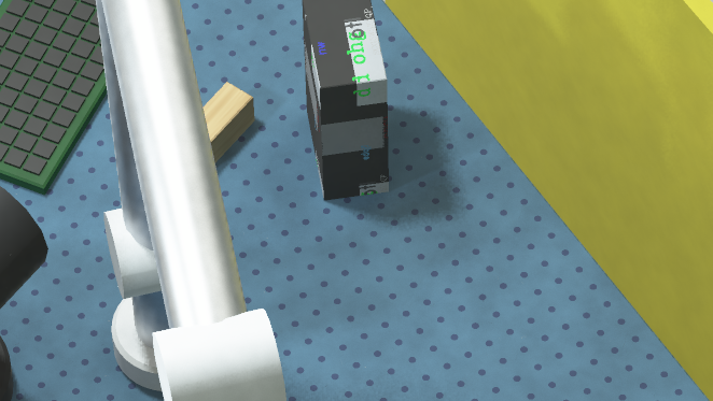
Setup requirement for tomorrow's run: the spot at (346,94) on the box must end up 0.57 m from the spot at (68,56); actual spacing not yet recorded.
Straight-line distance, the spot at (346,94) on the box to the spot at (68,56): 0.33 m.
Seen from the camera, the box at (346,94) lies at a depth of 3.68 m.
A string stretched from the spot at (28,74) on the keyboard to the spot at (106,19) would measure 0.63 m.
